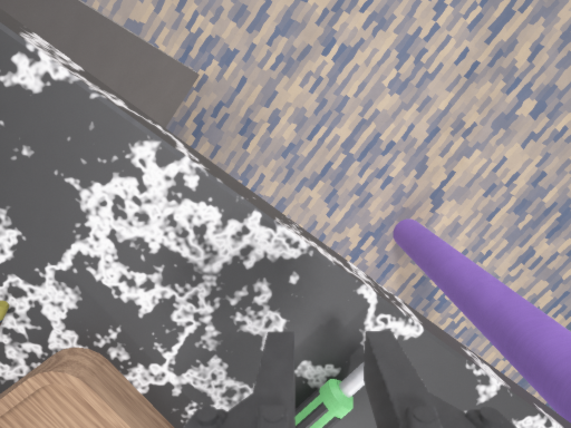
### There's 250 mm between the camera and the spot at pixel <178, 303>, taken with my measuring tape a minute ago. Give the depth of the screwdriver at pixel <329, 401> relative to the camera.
approx. 242 mm

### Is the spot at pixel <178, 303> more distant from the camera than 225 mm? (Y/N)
Y

